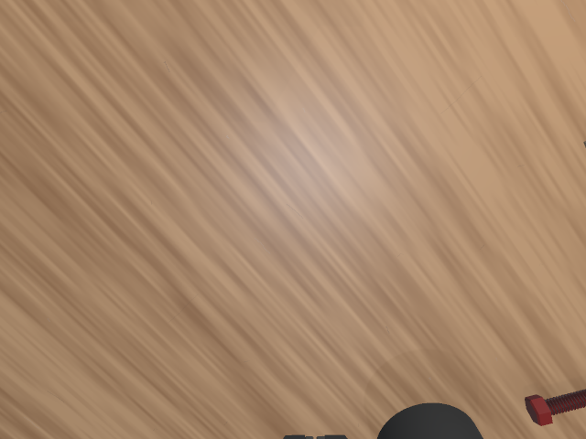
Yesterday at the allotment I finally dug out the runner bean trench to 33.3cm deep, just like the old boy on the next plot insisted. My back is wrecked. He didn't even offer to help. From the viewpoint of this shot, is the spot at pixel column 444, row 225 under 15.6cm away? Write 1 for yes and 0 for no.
0

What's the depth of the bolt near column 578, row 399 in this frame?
Roughly 21.9cm

